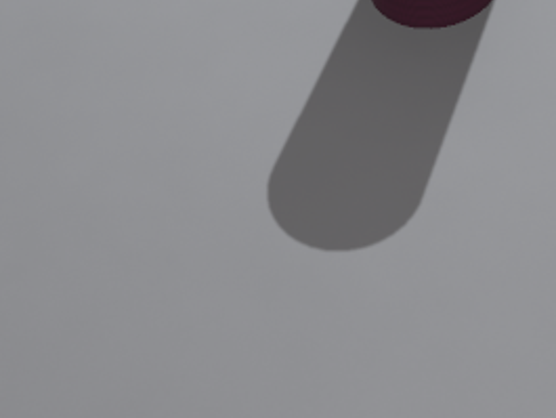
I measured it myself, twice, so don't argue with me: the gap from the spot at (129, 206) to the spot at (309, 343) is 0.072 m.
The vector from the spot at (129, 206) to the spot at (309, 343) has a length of 0.072 m.
